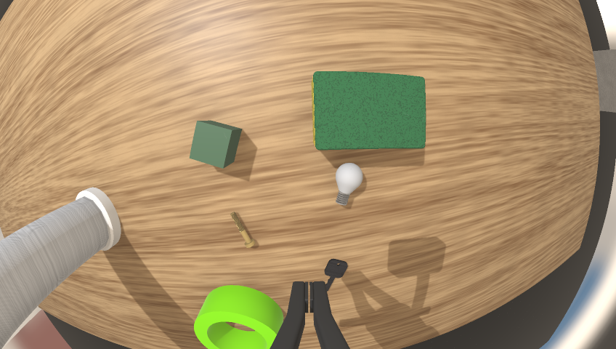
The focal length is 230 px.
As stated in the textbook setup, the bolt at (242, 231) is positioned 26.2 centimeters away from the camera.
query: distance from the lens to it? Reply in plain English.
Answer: The camera is 26.2 centimeters from the bolt at (242, 231).
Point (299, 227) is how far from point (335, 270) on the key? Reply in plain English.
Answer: I get 7.8 centimeters.
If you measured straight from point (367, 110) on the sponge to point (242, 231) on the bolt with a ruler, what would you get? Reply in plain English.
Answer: I get 19.1 centimeters.
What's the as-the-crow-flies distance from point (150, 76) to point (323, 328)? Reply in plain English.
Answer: It comes to 31.3 centimeters.
